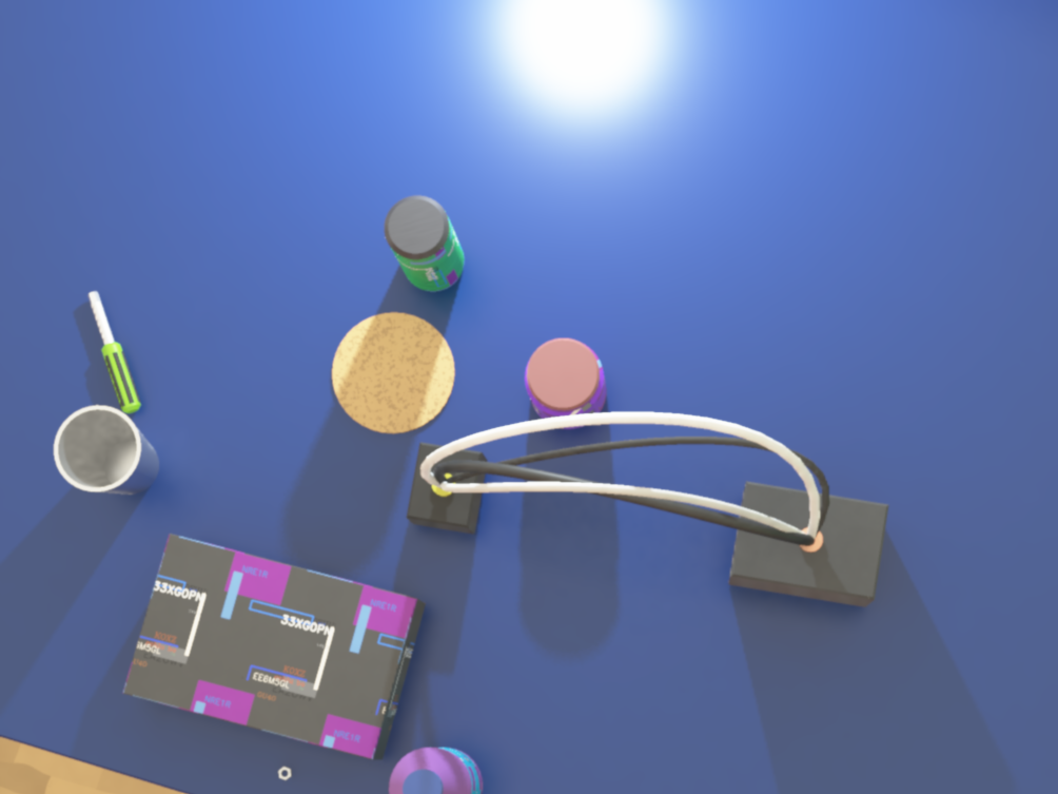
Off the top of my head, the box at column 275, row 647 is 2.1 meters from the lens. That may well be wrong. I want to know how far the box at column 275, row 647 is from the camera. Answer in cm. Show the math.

Actual span ≈ 13.4 cm
Edge pixels: (253, 726), (295, 566)
Span in pixels = √((295 − 253)² + (726 − 566)²) = 165 px
Focal length ≈ 2240 px
Distance = focal length × actual span / span in pixels = 2240 × 13.4 / 165 = 181.9 cm
